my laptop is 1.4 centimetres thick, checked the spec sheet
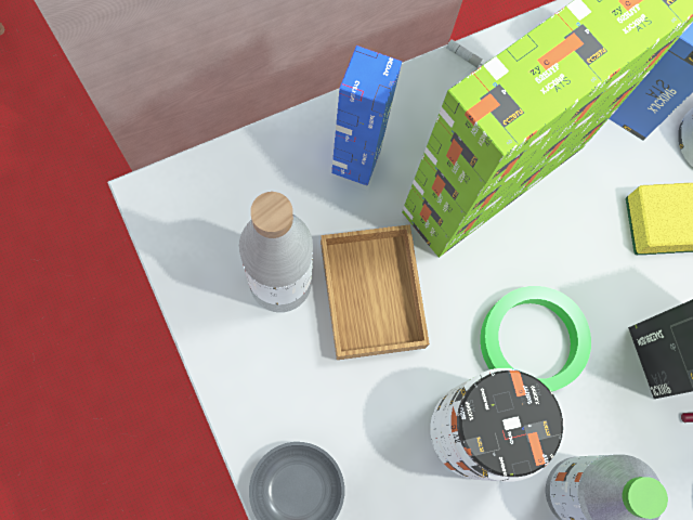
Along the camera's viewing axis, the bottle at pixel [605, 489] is 65.8 centimetres out.
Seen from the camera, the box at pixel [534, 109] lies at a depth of 56.9 centimetres.
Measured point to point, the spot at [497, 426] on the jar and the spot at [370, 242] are 24.5 centimetres apart.
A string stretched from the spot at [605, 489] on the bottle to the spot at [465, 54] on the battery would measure 45.7 centimetres.
